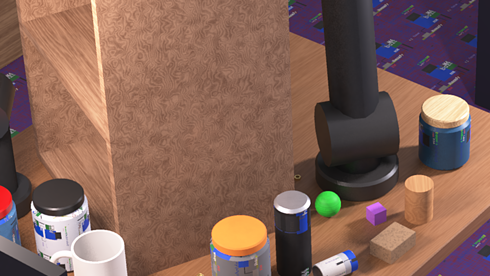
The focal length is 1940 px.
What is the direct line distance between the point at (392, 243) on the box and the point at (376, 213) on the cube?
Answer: About 0.08 m apart.
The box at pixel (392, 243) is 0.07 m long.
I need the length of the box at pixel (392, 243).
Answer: 0.07 m.
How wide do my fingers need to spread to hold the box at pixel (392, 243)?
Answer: 0.05 m
